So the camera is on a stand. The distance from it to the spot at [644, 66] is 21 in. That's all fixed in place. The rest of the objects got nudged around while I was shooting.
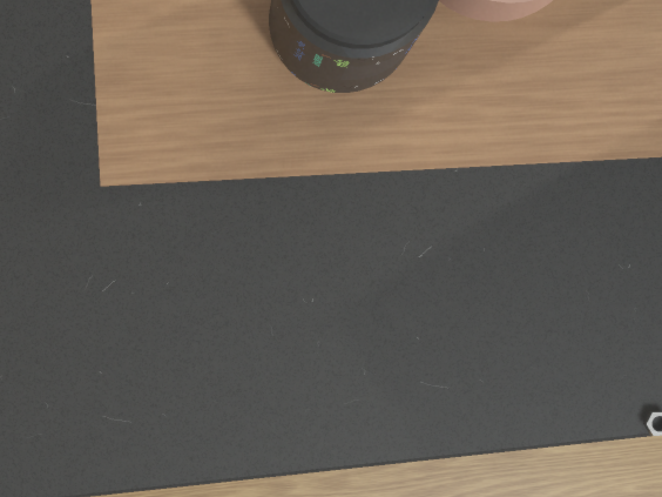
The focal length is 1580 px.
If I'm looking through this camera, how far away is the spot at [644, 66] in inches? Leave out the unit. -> 21
